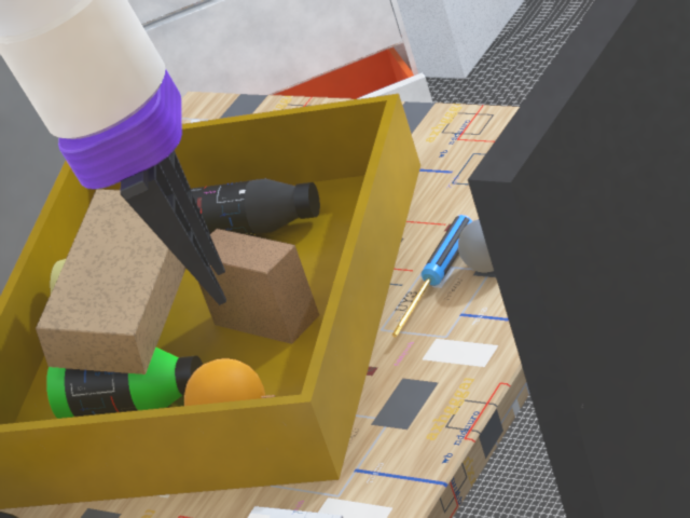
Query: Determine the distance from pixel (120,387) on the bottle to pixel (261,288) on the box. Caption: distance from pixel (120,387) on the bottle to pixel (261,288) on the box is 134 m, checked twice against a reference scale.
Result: About 134 mm, going by the photo. Is 134 m a typo?
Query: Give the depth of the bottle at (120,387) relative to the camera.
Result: ~1709 mm
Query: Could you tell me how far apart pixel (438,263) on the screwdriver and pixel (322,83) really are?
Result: ~1345 mm
